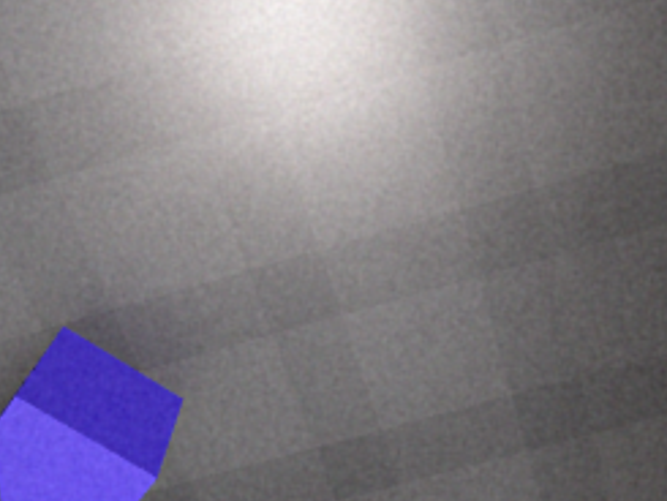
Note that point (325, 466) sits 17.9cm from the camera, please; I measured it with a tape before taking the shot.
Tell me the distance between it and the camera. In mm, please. Point (325, 466) has a depth from the camera of 179 millimetres.
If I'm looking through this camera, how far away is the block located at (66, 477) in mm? Along the camera's viewing axis, the block located at (66, 477) is 149 millimetres out.
